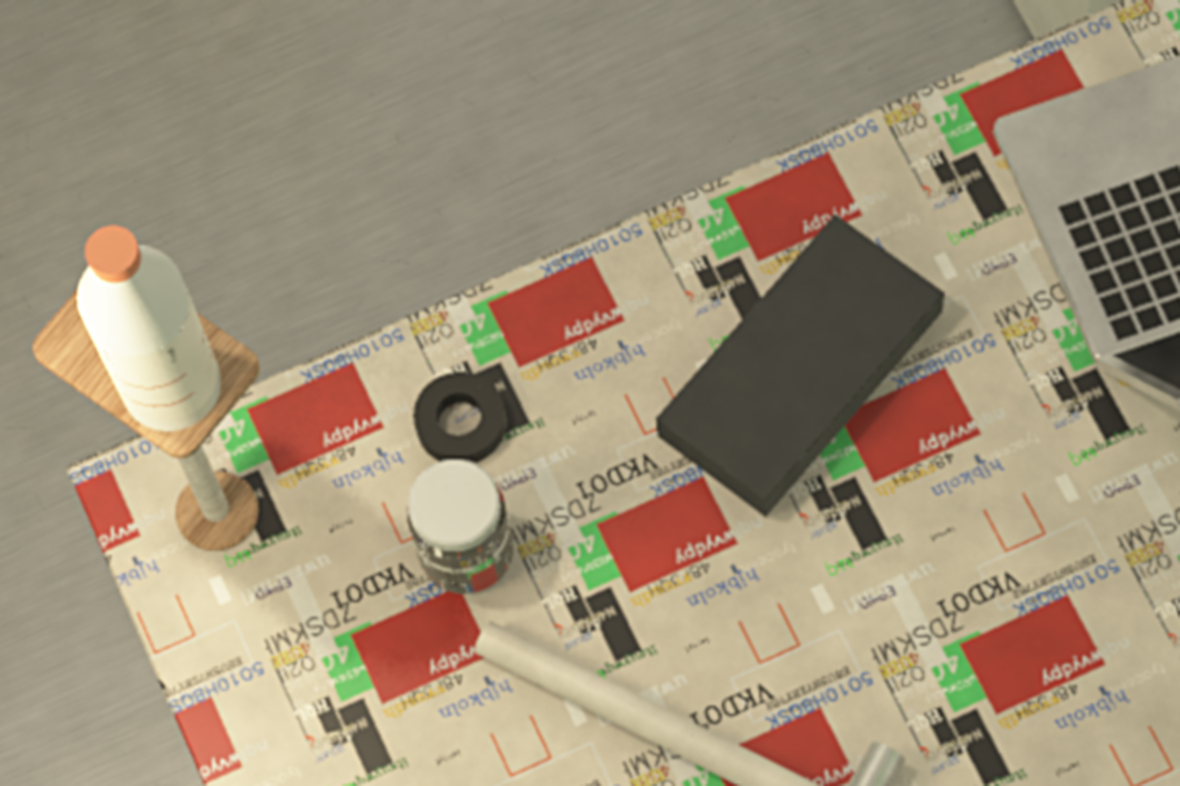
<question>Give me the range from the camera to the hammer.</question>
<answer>2.23 m from the camera.</answer>
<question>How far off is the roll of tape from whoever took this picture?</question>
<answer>About 2.33 m from the camera.</answer>
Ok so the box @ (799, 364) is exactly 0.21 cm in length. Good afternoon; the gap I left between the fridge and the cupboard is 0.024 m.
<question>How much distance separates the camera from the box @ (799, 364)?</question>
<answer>Somewhere near 2.3 m.</answer>
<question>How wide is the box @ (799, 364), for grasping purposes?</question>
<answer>0.1 m or so.</answer>
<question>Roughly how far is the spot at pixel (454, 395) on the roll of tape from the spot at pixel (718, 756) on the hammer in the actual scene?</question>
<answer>Looks like 0.33 m.</answer>
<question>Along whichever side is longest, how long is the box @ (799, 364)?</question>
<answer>I think there's been a mix-up: it looks like 0.21 m, not 0.21 cm.</answer>
